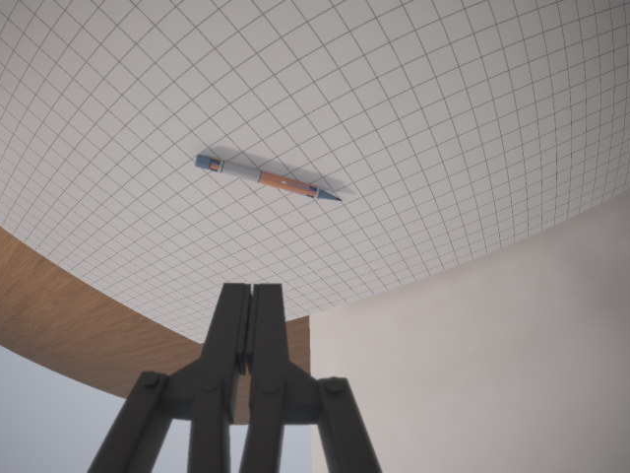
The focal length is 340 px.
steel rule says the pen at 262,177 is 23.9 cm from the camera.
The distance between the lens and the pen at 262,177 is 23.9 cm.
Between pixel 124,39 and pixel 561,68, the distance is 29.5 cm.
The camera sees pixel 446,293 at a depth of 73.6 cm.
